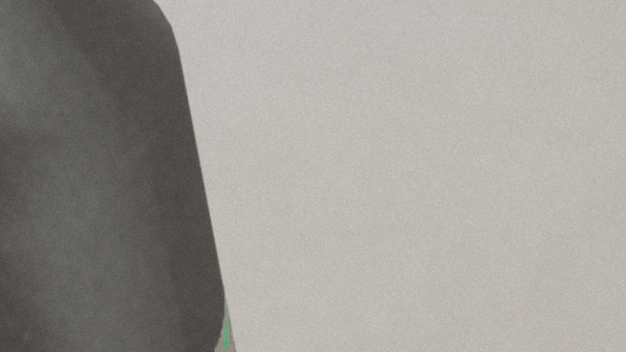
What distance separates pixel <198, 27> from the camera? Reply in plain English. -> About 179.7 cm.
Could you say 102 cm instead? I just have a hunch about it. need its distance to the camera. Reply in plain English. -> It's roughly 179.7 cm from the lens.
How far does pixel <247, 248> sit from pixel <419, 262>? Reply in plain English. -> approx 11.3 cm
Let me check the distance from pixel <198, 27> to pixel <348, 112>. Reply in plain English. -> Around 14.2 cm.
